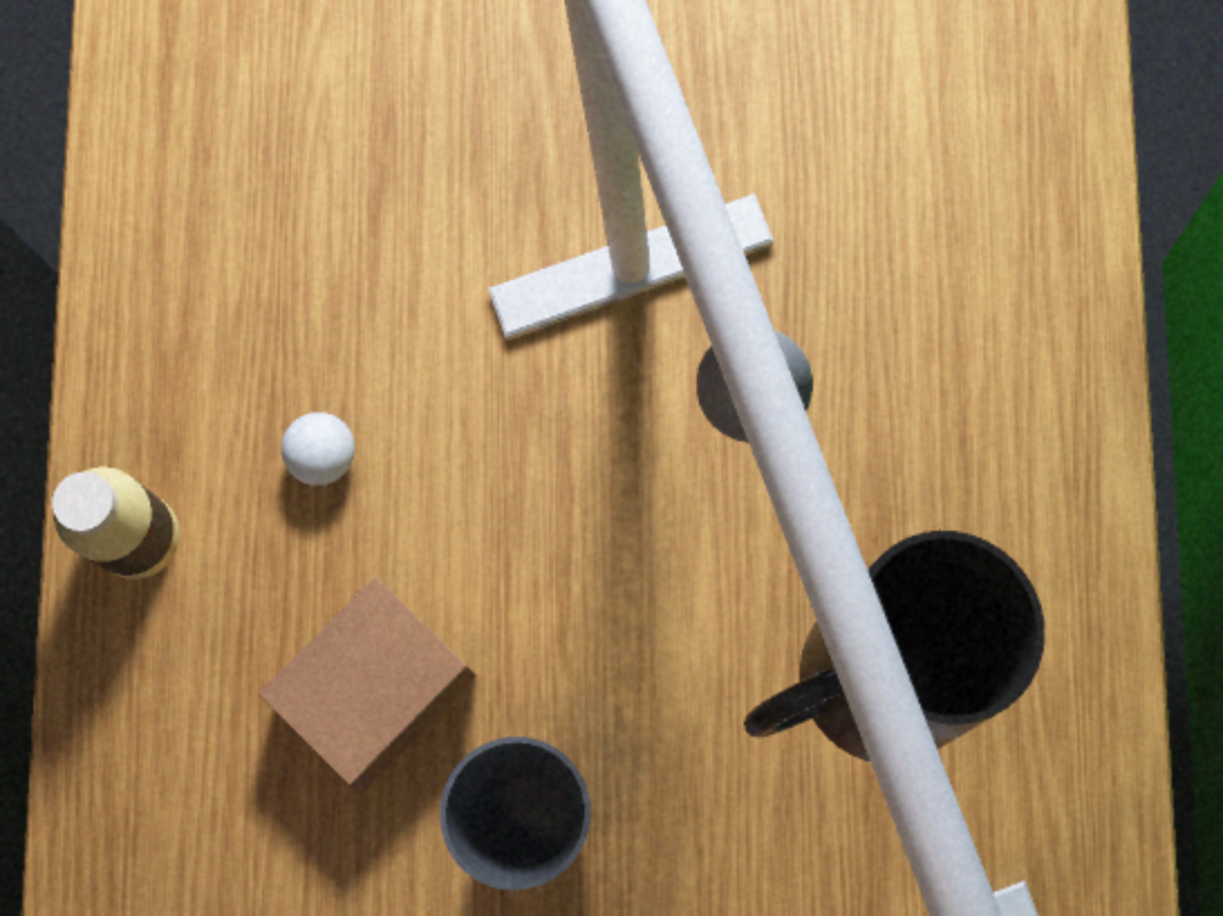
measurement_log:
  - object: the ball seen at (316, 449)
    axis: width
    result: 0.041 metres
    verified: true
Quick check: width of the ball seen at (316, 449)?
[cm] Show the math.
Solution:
Actual size ~ 4.1 cm (from the question)
So the width is 4.1 cm.
